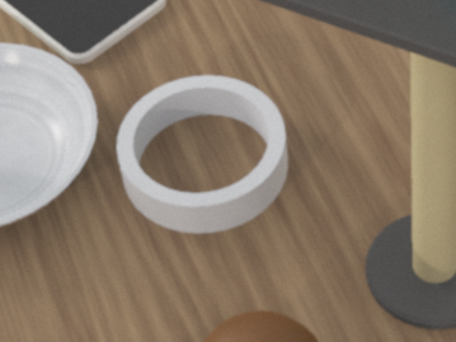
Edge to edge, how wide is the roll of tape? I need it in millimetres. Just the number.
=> 92
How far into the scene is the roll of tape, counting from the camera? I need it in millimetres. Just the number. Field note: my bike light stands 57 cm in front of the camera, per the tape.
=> 839
